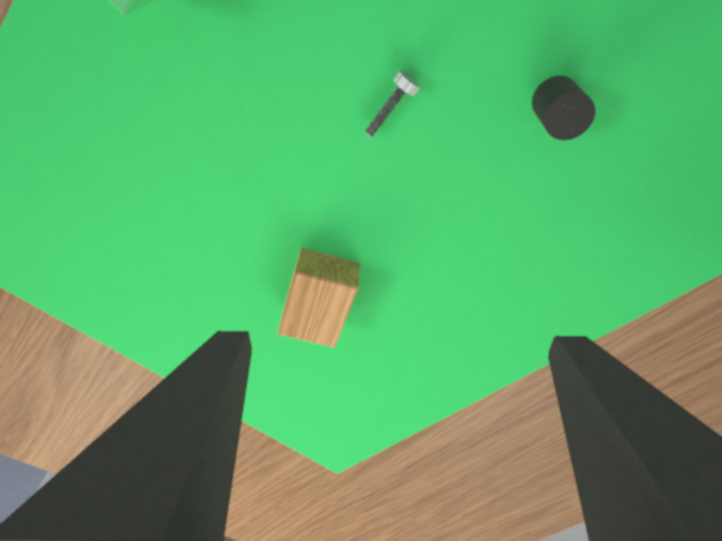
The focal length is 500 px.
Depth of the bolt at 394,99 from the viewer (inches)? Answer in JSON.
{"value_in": 10.4}

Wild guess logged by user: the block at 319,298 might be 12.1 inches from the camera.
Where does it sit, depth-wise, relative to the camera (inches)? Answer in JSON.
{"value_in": 12.8}

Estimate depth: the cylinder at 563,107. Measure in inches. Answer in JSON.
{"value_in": 9.6}

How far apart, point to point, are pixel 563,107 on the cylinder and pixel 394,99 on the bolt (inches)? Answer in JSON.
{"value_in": 3.3}

